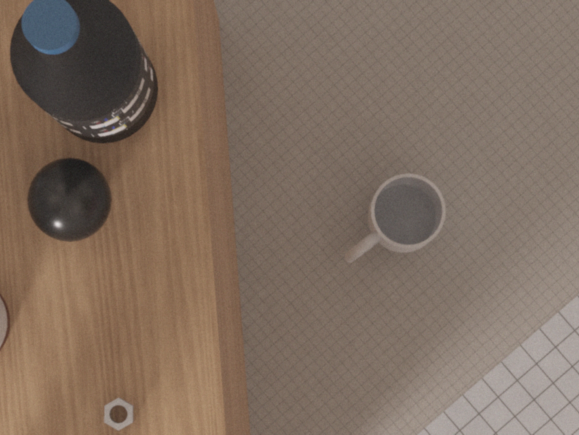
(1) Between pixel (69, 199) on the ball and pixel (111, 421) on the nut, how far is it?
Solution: approximately 15.7 centimetres
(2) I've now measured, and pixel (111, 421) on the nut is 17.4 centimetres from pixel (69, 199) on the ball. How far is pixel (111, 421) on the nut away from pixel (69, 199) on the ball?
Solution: 17.4 centimetres
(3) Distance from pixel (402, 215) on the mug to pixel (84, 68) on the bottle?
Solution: approximately 89.2 centimetres
